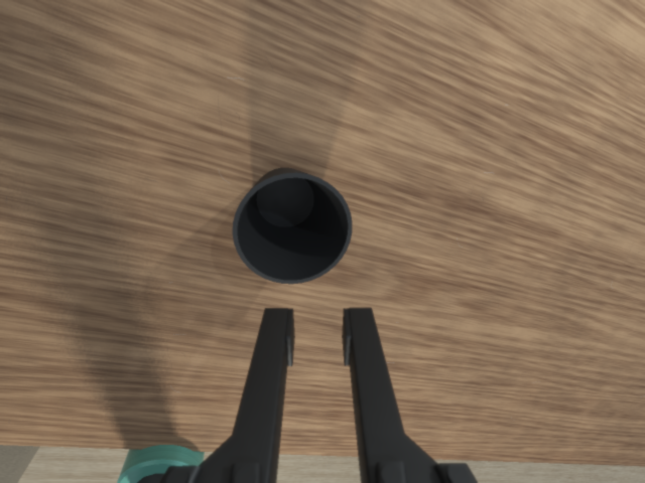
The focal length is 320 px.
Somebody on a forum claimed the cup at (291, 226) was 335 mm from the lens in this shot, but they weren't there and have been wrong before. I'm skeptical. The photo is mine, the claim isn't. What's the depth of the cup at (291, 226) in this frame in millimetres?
approximately 282 mm
